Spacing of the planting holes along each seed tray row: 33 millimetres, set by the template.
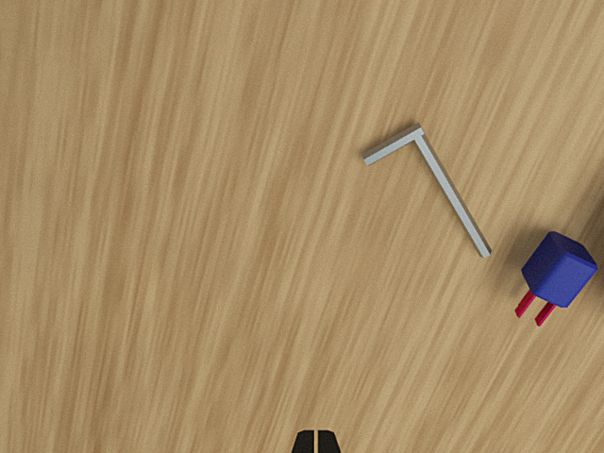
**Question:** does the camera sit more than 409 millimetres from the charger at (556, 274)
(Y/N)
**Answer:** N

